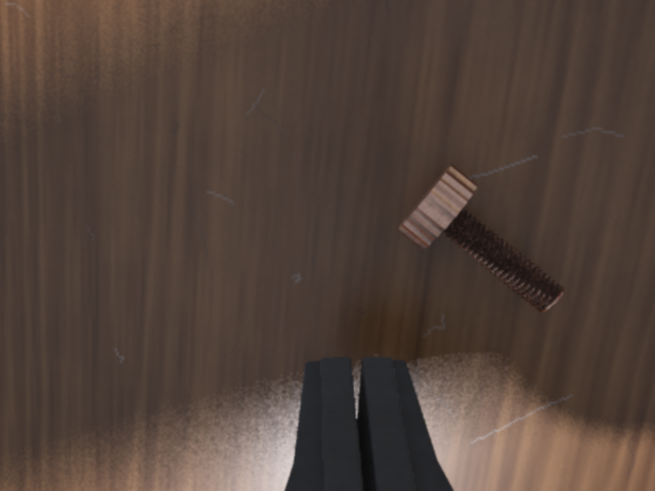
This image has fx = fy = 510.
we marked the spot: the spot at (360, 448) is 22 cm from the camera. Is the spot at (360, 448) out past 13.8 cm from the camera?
yes
